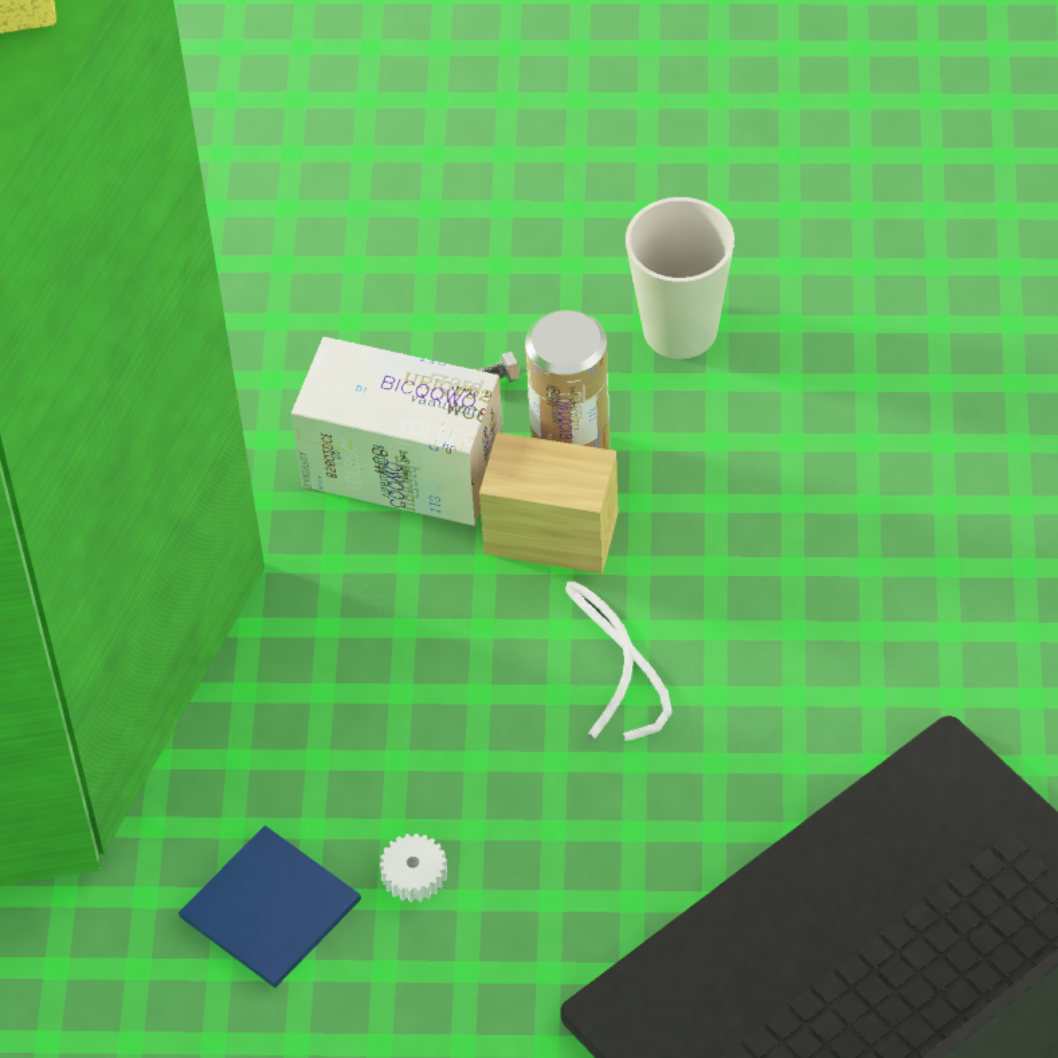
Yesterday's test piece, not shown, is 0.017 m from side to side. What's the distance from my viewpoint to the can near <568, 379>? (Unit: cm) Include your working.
Real size ~ 5.2 cm
Edge pixels: (528, 381), (607, 379)
Size in the image = sqrt((607 - 528)**2 + (381 - 379)**2) = 79 px
Focal length ~ 3890 px
Depth = focal length * real size / size in the image = 3890 * 5.2 / 79 = 256.1 cm
